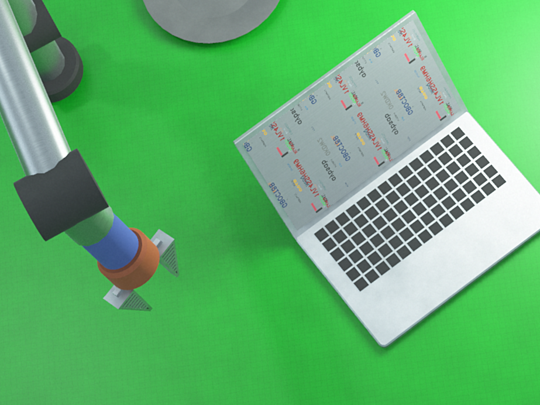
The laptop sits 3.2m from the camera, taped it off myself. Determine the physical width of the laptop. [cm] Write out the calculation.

Distance = 320.0 cm (as stated)
Endpoints: (303, 249), (476, 122)
Span in the image = √((476 − 303)² + (249 − 122)²) = 215 px
Focal length ≈ 1970 px
True span = distance × span in the image ÷ focal length = 320.0 × 215 ÷ 1970 = 34.9 cm
